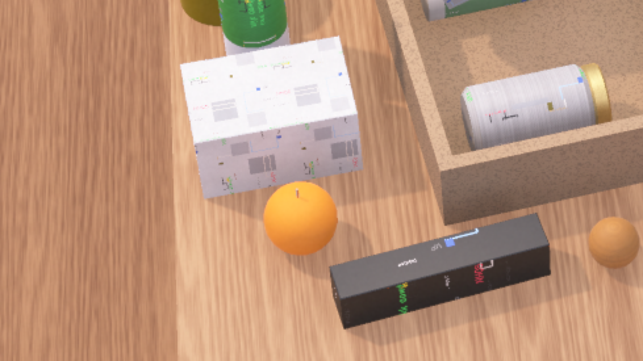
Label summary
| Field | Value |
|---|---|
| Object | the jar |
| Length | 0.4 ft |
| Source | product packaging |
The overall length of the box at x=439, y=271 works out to 0.6 ft.
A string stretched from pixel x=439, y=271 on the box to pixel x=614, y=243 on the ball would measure 0.5 ft.
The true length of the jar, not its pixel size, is 0.4 ft.
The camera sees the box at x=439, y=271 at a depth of 7.2 ft.
